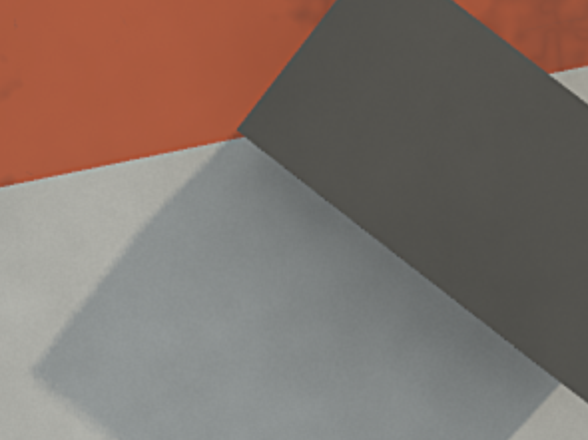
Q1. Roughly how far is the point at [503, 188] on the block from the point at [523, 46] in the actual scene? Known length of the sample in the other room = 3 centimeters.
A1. My estimate is 6.8 centimeters.

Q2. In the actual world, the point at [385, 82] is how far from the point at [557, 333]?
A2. About 6.9 centimeters apart.

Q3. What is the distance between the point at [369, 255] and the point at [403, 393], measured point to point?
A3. It comes to 4.1 centimeters.

